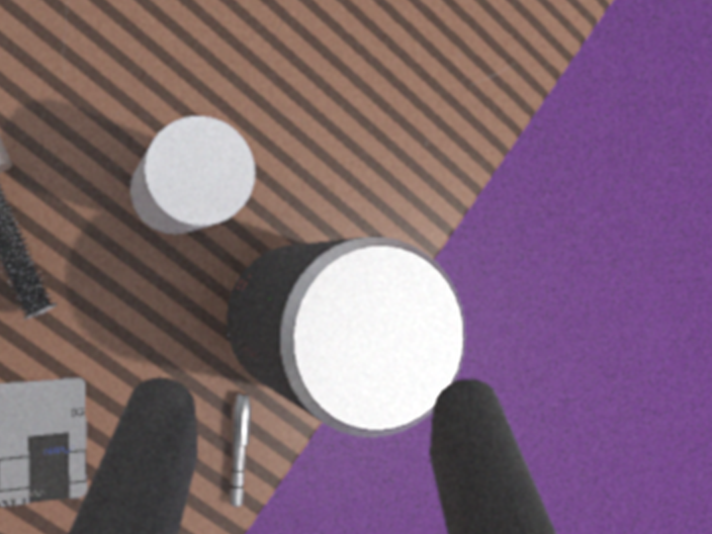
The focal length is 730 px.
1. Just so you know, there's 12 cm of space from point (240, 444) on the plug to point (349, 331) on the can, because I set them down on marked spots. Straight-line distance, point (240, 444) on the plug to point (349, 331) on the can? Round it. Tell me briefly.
12 cm, going by the figure you gave.
